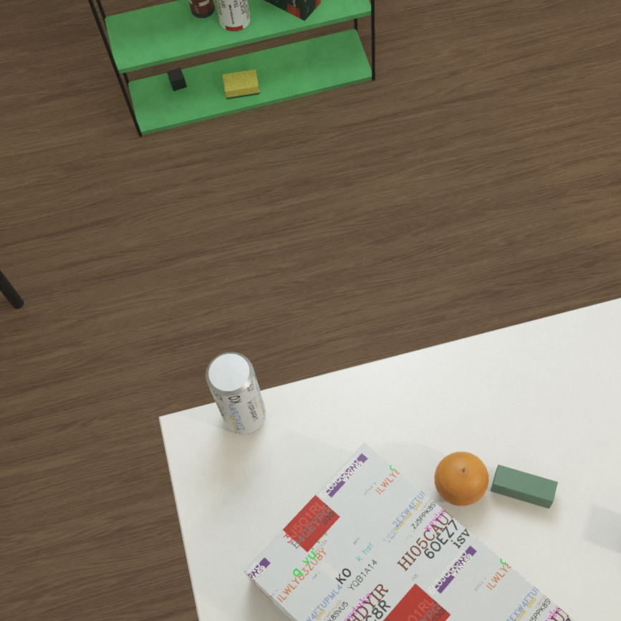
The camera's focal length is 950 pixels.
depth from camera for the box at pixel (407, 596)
40.2 inches
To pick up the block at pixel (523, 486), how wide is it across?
1.2 inches
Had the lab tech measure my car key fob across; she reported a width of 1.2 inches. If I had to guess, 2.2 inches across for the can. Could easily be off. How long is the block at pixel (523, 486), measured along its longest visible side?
2.8 inches
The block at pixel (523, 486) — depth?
43.1 inches
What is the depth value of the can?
40.9 inches
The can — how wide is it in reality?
2 inches
